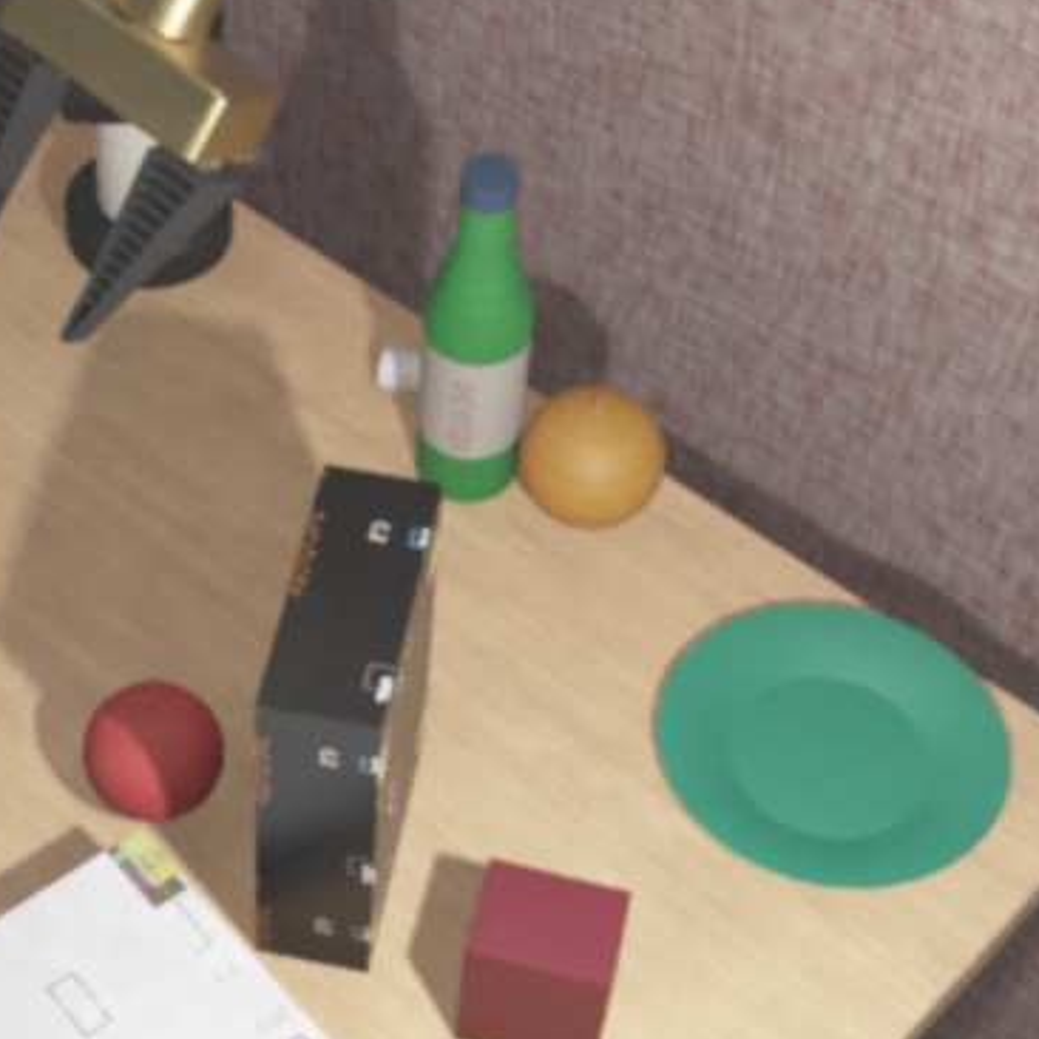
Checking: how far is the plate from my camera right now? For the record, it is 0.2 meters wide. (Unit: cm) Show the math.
Real span = 20.0 cm (as stated)
Opposite edges: (663, 690), (1002, 803)
Span in pixels = √((1002 - 663)² + (803 - 690)²) = 357 px
Focal length ≈ 2690 px
Distance from the camera = focal length × real span / span in pixels = 2690 × 20.0 / 357 = 150.7 cm
